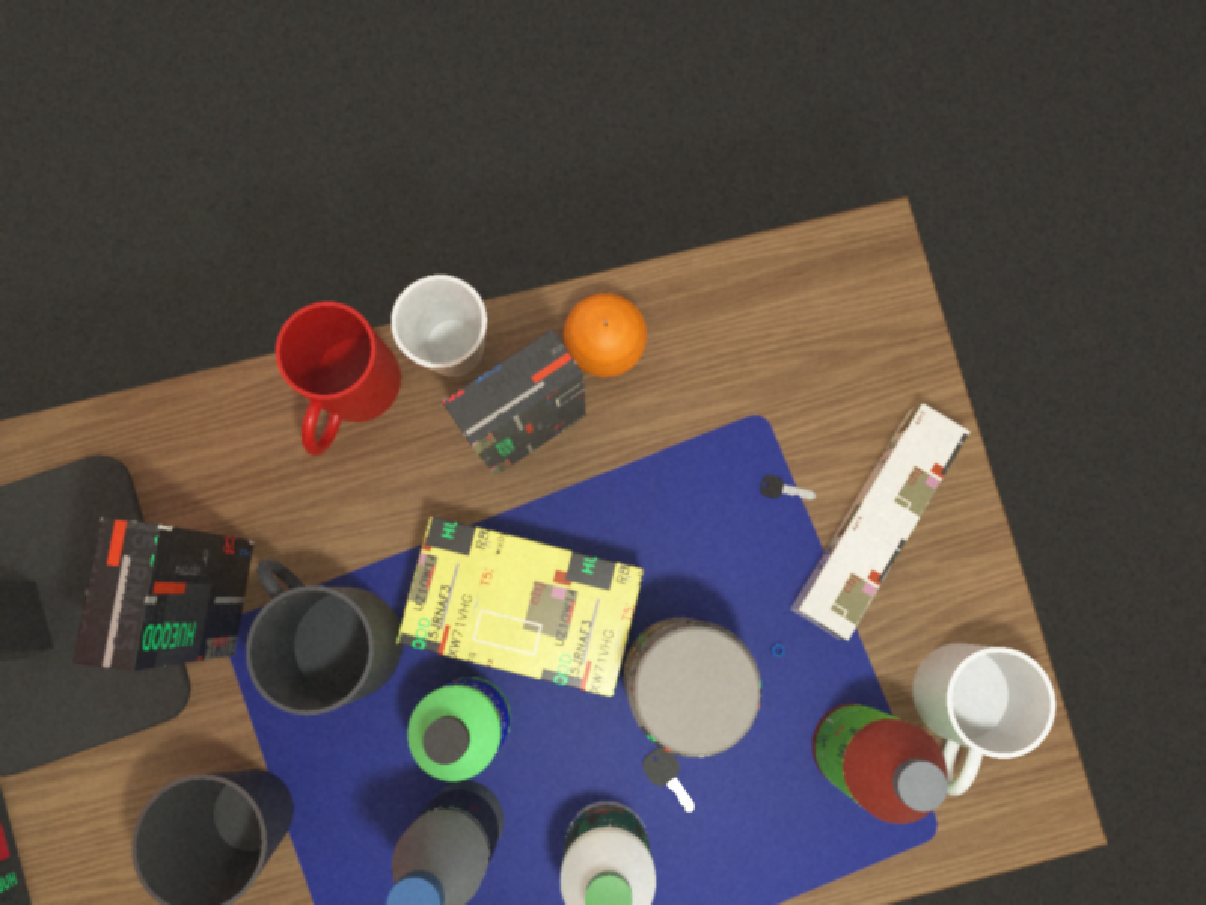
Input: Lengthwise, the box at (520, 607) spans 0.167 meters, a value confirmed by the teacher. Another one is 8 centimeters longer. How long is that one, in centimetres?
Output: That would be 24.7 centimeters.
